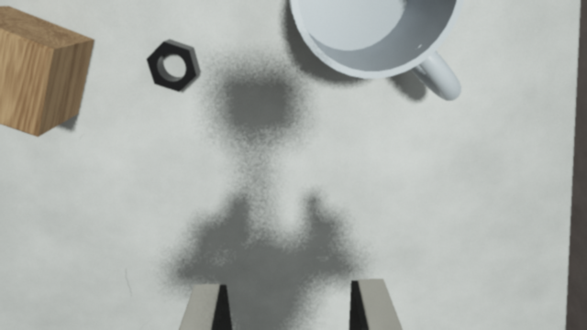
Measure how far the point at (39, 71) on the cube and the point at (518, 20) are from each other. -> 266 millimetres
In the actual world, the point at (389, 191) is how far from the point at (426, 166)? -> 31 millimetres
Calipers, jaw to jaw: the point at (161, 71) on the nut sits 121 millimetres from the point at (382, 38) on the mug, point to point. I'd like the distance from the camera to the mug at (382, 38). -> 221 millimetres
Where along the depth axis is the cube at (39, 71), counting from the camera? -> 184 millimetres
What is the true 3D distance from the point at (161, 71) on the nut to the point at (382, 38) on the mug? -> 121 millimetres
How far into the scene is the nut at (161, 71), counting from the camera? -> 221 millimetres
